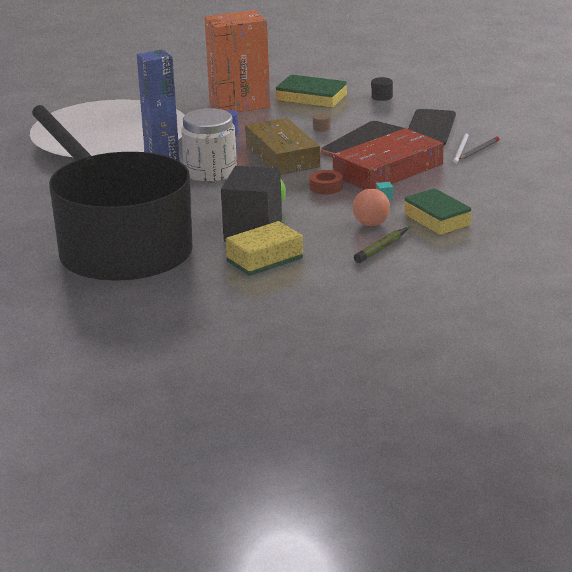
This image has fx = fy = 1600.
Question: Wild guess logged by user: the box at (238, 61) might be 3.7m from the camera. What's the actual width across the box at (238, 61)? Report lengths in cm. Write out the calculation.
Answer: Depth ≈ 281.9 cm
Edges: (207, 63), (268, 59)
Size in pixels = sqrt((268 - 207)^2 + (63 - 59)^2) = 61 px
Real size = depth * size in pixels / focal length = 281.9 * 61 / 1600 = 10.7 cm
